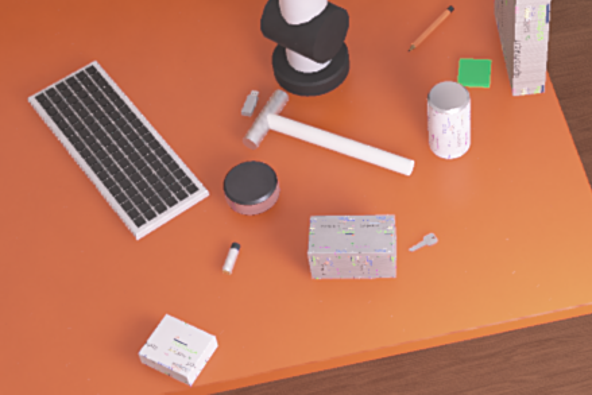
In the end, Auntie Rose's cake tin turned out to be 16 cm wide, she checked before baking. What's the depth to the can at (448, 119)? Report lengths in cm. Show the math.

Physical size ~ 6.3 cm
Endpoints: (428, 120), (468, 119)
Size in the image = sqrt((468 - 428)**2 + (120 - 119)**2) = 40 px
Focal length ~ 1250 px
Distance = focal length * physical size / size in the image = 1250 * 6.3 / 40 = 196.9 cm
